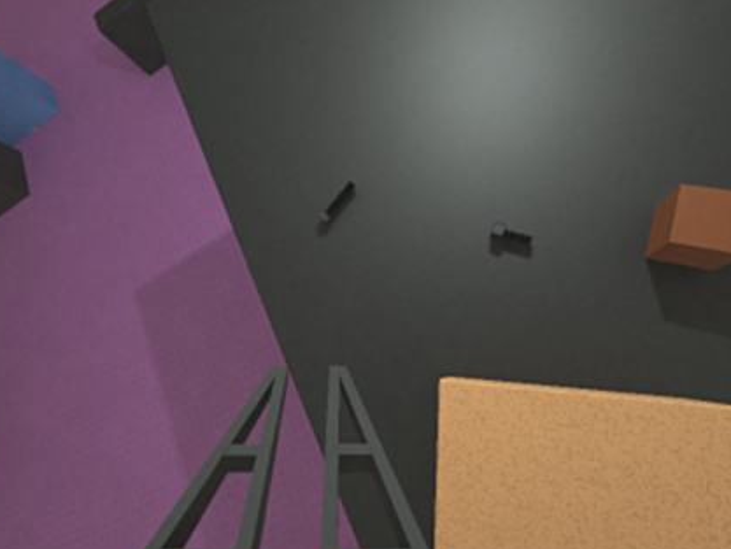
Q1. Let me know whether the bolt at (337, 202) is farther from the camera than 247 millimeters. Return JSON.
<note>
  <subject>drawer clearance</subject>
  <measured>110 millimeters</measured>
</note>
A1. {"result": true}

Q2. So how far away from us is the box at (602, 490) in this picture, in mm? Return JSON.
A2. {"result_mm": 192}

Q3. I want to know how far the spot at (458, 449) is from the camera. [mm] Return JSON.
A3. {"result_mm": 210}

